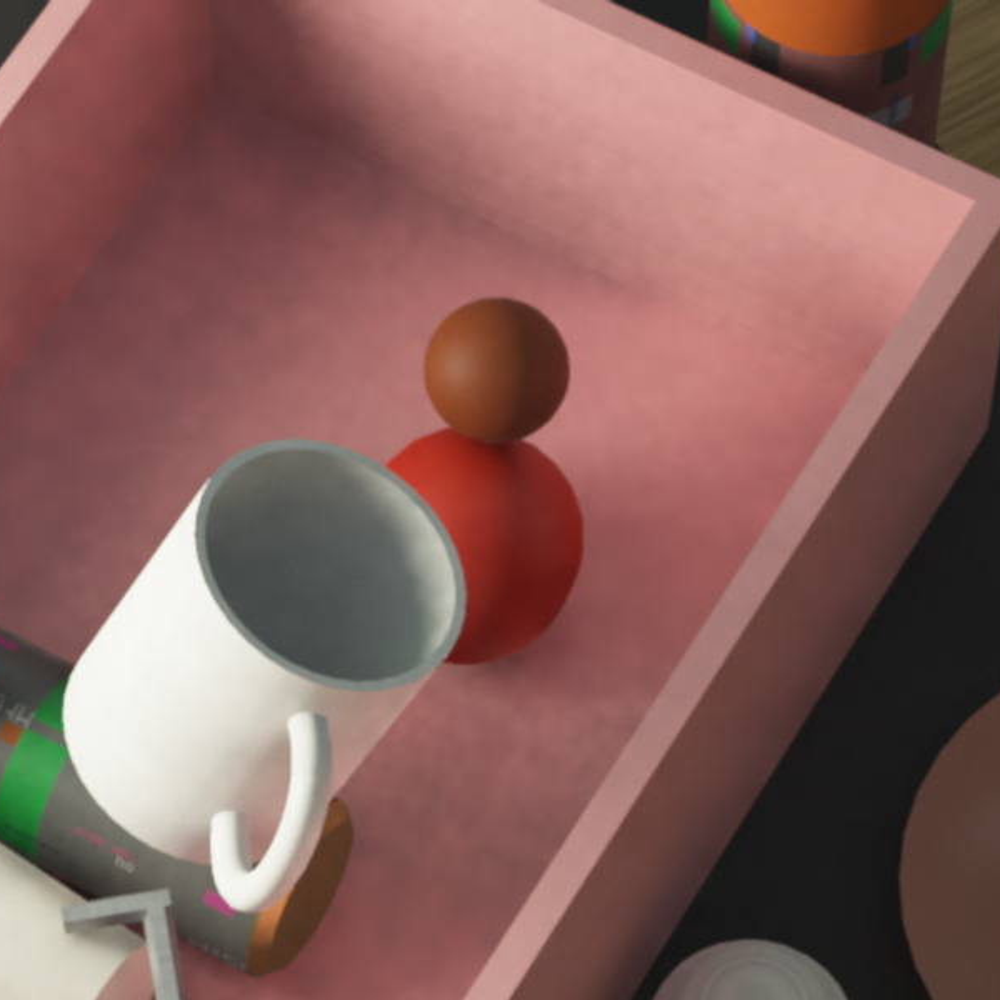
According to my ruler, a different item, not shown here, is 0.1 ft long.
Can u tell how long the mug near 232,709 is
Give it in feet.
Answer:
0.4
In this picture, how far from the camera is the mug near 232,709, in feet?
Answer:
5.1
